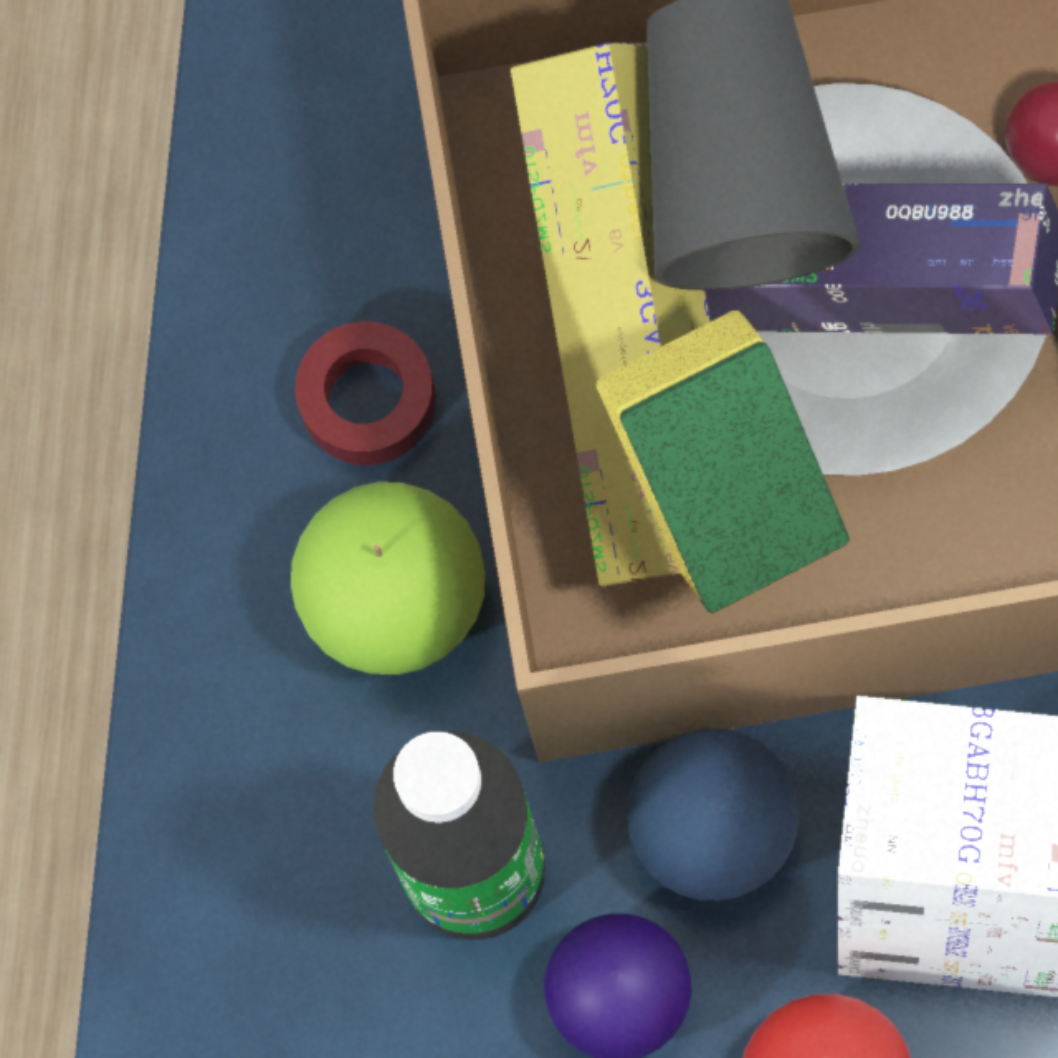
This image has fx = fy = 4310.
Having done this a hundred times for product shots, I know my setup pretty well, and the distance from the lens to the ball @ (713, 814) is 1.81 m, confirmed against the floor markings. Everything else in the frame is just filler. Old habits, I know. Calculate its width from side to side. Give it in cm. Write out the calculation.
Depth: about 181.0 cm, as given
Edges: (627, 814), (797, 814)
Apparent size = 797 - 627 = 170 px
Actual size = depth * apparent size / focal length = 181.0 * 170 / 4310 = 7.1 cm
